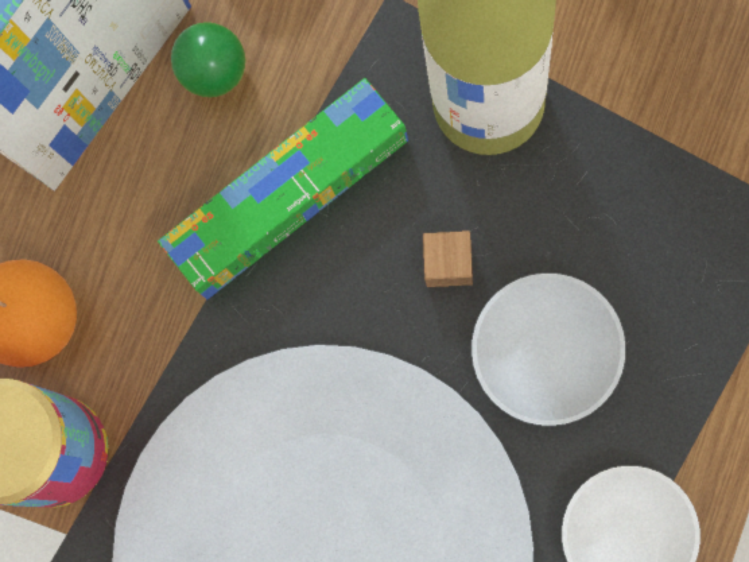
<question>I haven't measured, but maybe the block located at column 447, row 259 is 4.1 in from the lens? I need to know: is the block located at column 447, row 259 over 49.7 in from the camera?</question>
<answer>No.</answer>
